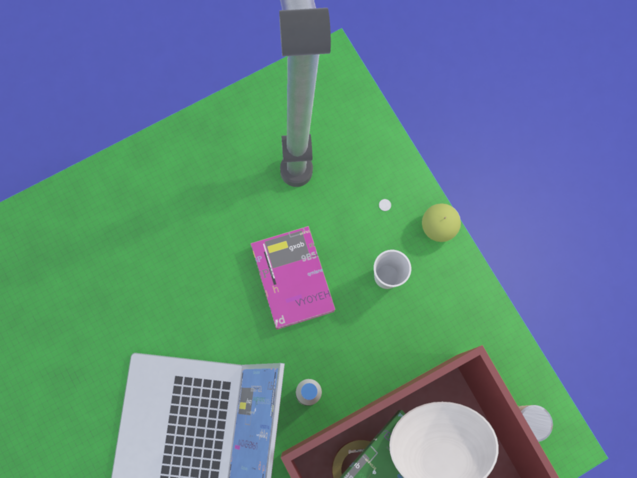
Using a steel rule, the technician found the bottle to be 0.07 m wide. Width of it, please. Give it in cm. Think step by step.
Actual size ≈ 7.0 cm, as given
There's nothing to calculate: the width is 7.0 cm.
